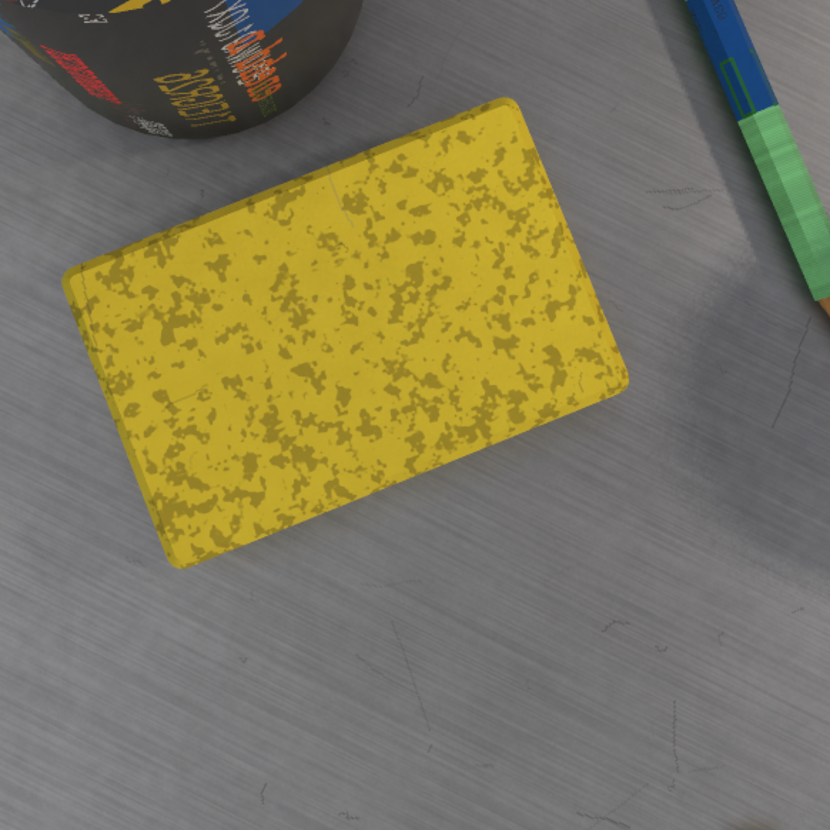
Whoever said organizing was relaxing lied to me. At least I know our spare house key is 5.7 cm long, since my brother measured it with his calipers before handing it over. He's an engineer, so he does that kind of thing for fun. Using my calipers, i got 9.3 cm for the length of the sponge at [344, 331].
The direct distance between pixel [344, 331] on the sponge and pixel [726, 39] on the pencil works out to 10 cm.
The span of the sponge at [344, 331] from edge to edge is 6 cm.
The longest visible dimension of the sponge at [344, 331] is 9.3 cm.
